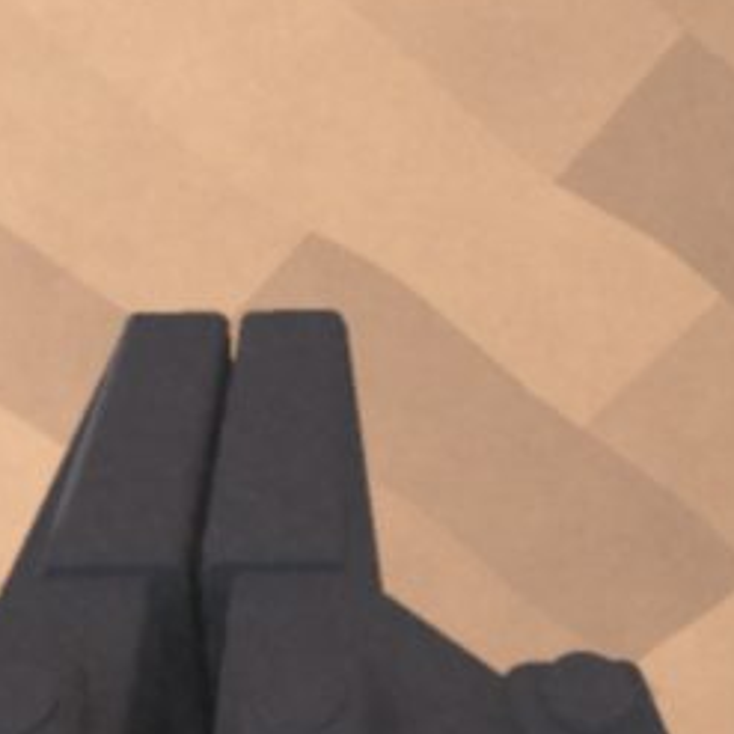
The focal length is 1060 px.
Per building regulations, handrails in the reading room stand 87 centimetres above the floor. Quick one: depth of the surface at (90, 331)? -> 27.2 centimetres.
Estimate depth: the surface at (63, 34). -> 23.5 centimetres.
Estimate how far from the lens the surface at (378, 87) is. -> 24.1 centimetres.
